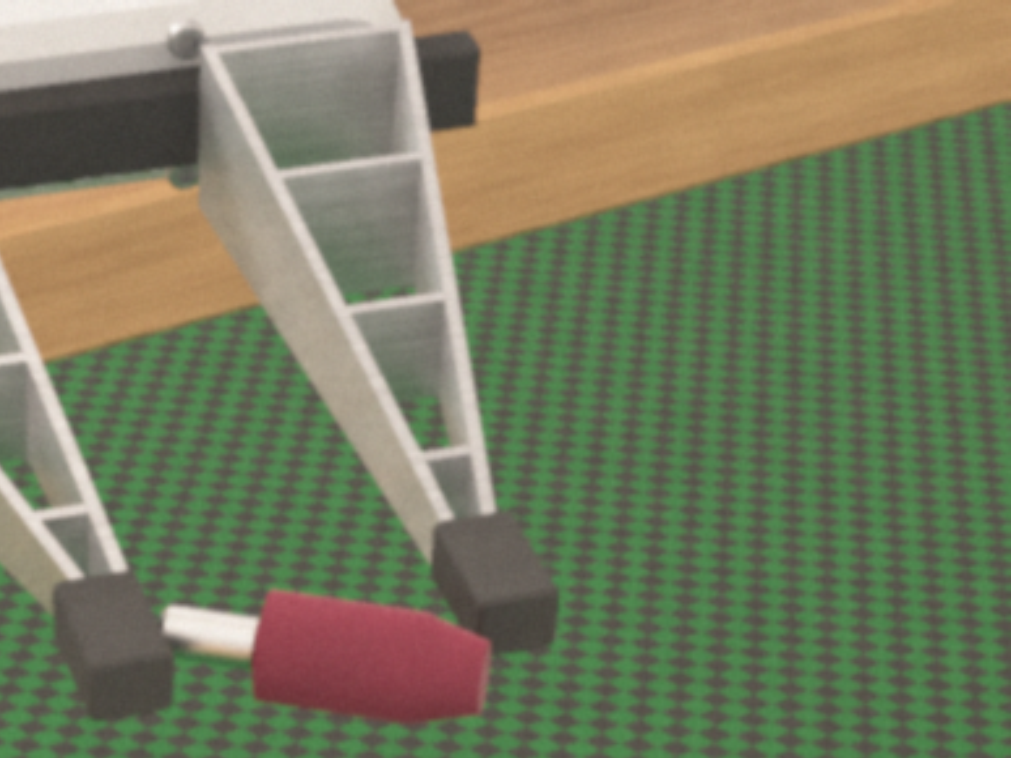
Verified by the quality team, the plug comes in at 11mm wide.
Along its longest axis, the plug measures 32mm.
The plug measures 11mm across.
